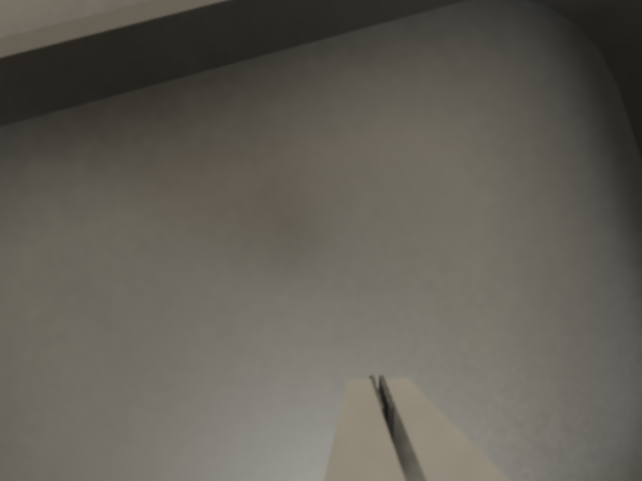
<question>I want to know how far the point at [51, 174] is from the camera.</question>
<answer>The range from the camera to the point at [51, 174] is 16.8 cm.</answer>
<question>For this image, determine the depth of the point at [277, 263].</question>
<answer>The camera depth at the point at [277, 263] is 18 cm.</answer>
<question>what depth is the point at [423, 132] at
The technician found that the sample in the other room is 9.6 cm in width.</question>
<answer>The point at [423, 132] is at a depth of 18.9 cm.</answer>
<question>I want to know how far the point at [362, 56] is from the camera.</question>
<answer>The distance from the camera to the point at [362, 56] is 18.5 cm.</answer>
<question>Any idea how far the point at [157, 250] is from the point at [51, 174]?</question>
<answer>Going straight from the point at [157, 250] to the point at [51, 174] covers 4.3 cm.</answer>
